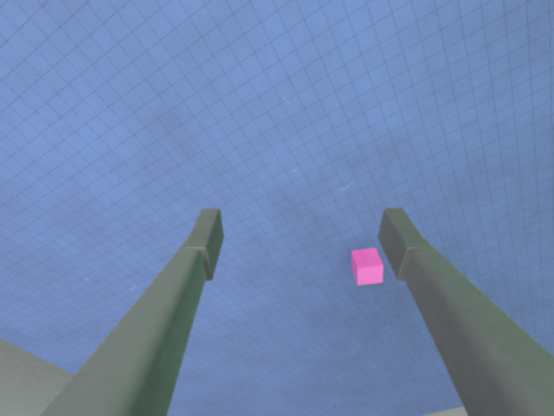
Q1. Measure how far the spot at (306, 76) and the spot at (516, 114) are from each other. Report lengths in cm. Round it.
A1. About 18 centimeters

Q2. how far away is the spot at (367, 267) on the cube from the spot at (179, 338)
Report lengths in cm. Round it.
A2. About 23 centimeters

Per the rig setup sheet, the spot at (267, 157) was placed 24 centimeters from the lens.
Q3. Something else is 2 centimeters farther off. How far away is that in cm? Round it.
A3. 26 centimeters

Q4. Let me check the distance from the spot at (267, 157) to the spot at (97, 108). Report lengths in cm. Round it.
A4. About 14 centimeters

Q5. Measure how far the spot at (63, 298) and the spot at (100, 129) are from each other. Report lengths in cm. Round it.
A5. About 24 centimeters

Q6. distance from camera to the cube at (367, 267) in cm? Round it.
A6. About 28 centimeters

